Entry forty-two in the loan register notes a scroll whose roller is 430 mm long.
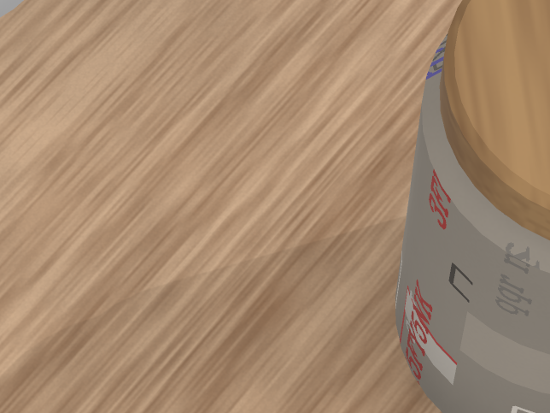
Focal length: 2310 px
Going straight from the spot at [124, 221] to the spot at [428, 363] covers 91 mm.
